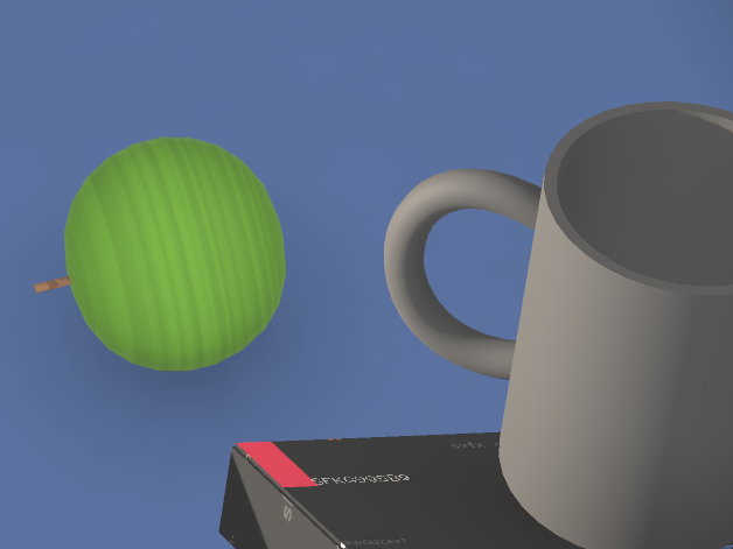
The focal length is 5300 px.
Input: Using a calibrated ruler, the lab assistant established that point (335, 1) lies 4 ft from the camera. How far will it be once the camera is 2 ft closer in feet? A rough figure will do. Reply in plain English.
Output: It works out to 2 ft.
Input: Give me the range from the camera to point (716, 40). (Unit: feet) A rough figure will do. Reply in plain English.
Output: That's 4 ft.
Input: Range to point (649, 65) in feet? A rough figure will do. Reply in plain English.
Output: It's 4 ft away.
